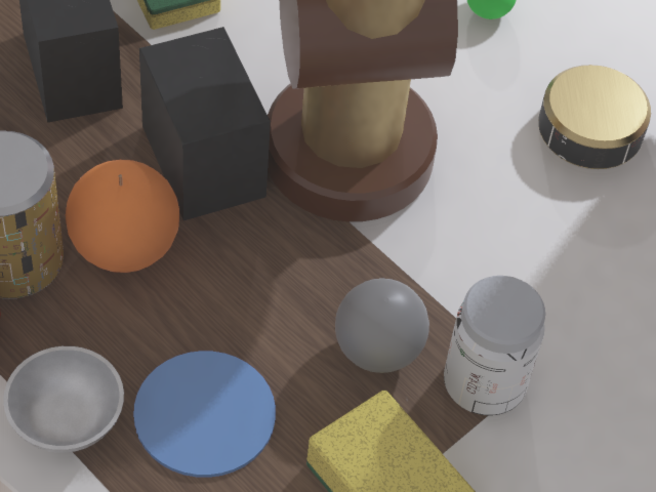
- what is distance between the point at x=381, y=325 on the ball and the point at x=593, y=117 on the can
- Looks like 278 mm.
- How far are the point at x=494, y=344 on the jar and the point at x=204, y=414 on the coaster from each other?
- That's roughly 212 mm.
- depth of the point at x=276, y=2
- About 1421 mm.
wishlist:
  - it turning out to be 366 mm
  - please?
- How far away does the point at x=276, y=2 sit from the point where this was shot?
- That's 1421 mm.
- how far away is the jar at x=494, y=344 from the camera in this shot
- Roughly 1127 mm from the viewpoint.
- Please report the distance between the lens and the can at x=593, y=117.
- Its depth is about 1324 mm.
